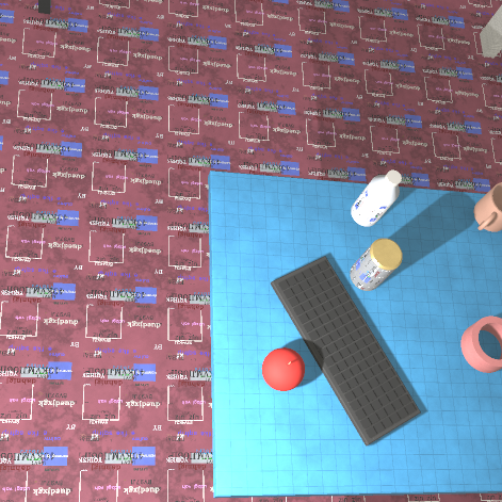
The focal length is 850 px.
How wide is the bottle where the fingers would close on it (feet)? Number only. 0.2
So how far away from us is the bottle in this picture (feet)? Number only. 5.5
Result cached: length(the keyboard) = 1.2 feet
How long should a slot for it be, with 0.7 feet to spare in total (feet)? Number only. 1.9
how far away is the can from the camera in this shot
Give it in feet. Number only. 5.5
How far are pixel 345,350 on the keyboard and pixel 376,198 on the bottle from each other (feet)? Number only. 1
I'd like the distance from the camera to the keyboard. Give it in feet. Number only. 5.6
